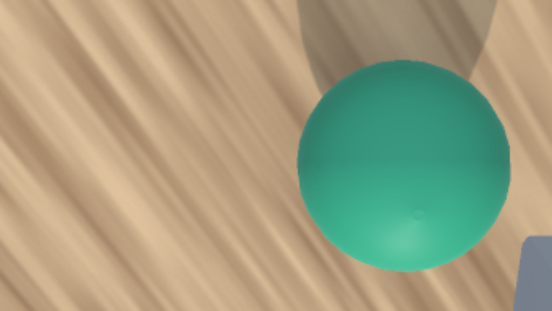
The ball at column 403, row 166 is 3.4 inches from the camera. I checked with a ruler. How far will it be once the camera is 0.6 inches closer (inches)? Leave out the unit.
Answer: 2.8
